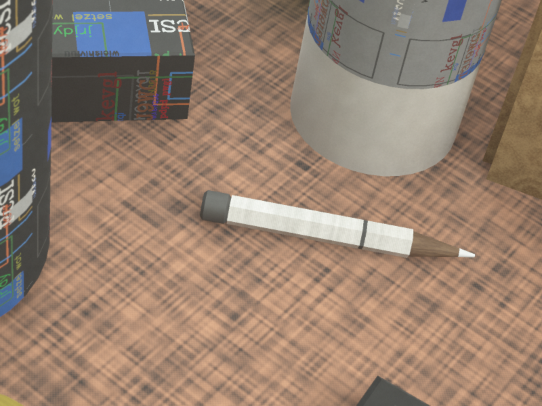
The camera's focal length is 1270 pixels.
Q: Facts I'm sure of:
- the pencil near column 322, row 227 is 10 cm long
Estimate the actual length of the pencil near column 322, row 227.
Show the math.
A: Physical span ≈ 10.0 cm (your figure)
So the length is 10.0 cm.
